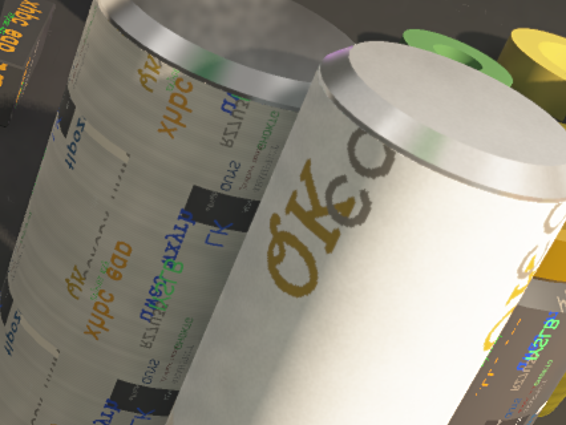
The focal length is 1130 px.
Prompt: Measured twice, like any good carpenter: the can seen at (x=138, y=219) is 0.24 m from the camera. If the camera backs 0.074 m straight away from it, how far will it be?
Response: 0.314 m

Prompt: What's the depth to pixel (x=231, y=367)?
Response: 0.22 m

